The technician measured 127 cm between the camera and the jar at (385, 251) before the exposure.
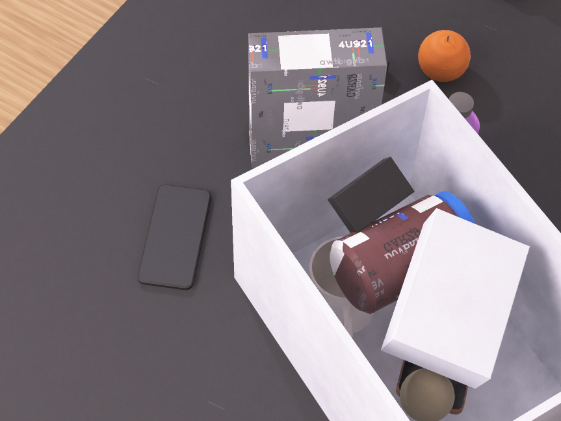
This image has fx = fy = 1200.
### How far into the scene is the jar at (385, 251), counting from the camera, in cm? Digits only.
127

